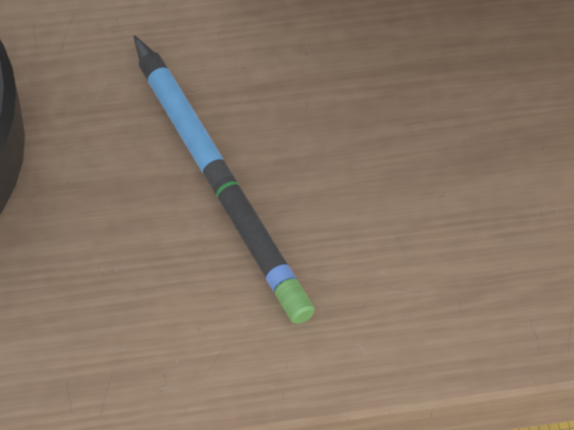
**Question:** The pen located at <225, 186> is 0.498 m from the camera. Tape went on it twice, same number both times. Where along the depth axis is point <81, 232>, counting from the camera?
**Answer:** 0.497 m

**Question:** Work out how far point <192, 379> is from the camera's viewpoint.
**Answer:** 0.469 m

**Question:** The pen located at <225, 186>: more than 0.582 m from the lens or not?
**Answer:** no

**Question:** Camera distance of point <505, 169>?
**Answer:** 0.512 m

